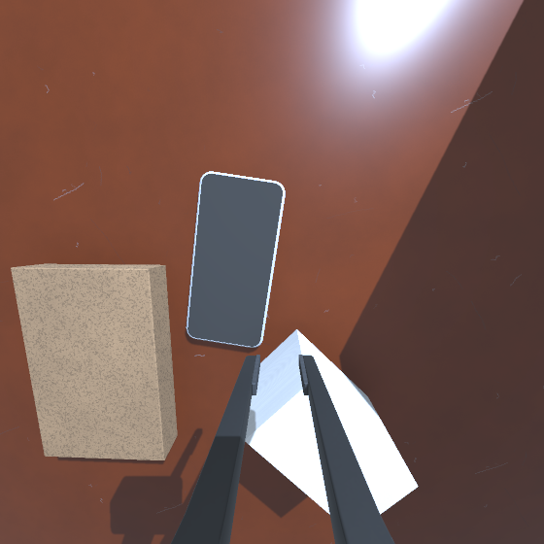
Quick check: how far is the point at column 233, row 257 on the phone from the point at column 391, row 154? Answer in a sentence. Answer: The point at column 233, row 257 on the phone and the point at column 391, row 154 are 150 mm apart.
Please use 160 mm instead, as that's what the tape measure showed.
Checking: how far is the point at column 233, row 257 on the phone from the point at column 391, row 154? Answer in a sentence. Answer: The 3D distance between the point at column 233, row 257 on the phone and the point at column 391, row 154 comes to 160 mm.
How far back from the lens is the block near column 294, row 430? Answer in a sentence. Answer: The range from the camera to the block near column 294, row 430 is 136 mm.
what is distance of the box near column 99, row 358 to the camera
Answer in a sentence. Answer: The range from the camera to the box near column 99, row 358 is 191 mm.
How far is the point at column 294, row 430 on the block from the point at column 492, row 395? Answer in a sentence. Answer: A string stretched from the point at column 294, row 430 on the block to the point at column 492, row 395 would measure 218 mm.
